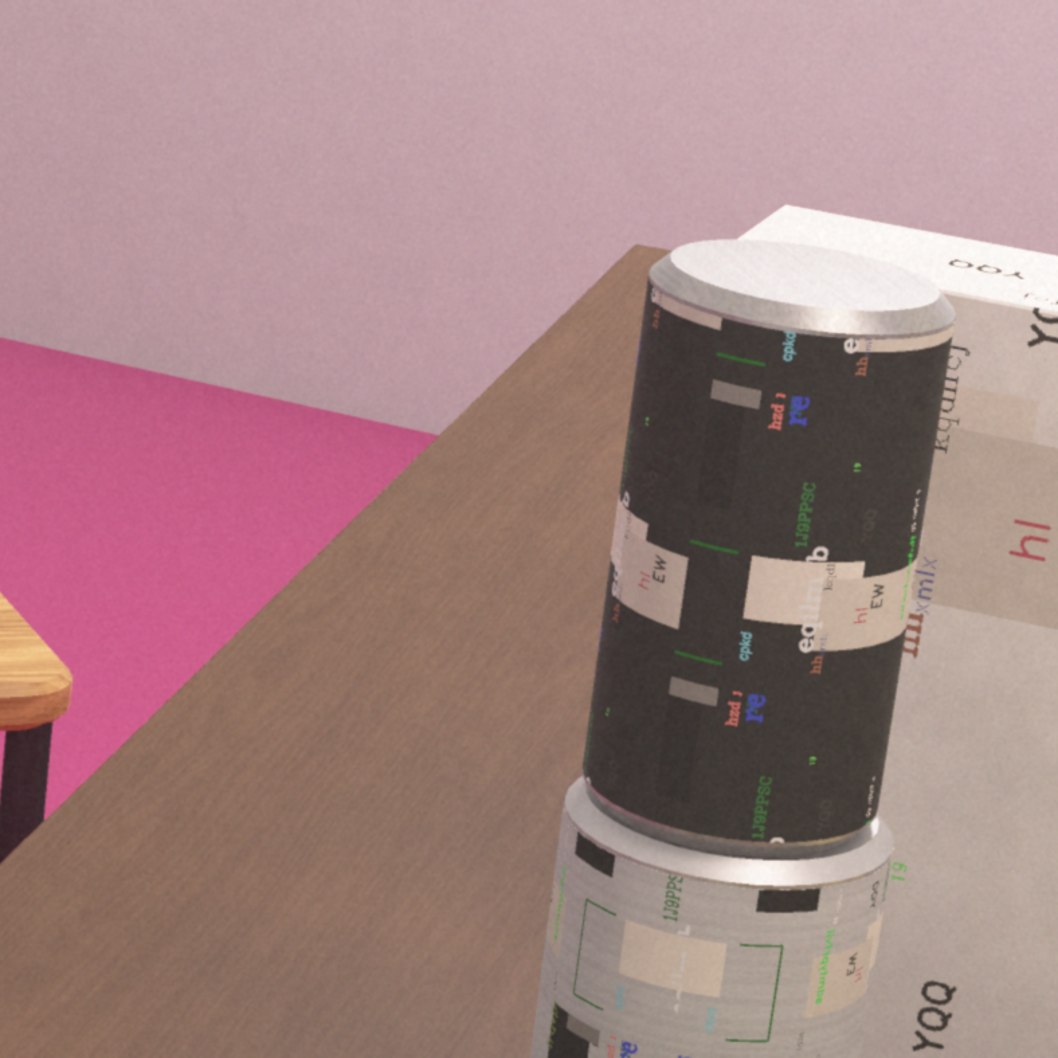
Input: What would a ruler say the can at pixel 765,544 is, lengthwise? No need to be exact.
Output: I make the can at pixel 765,544 about 13 centimeters.
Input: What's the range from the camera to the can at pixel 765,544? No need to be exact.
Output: 82 centimeters, roughly.
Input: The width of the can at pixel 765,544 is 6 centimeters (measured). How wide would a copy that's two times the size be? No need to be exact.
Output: Going by the figure you gave, it's 12 centimeters.
